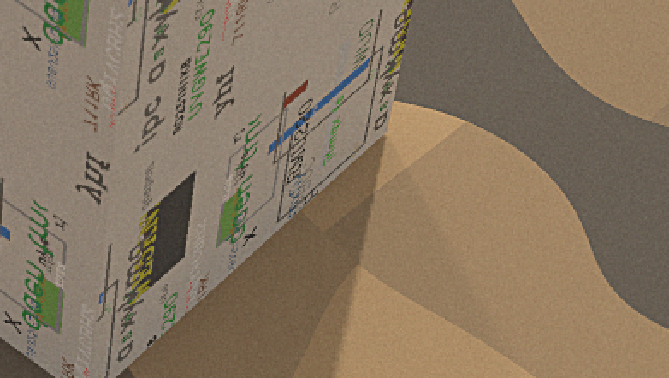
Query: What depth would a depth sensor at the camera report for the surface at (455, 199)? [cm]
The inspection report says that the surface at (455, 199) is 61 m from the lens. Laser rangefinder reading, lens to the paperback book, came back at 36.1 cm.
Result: That 61 m doesn't fit this picture. I'd estimate 60.7 cm.
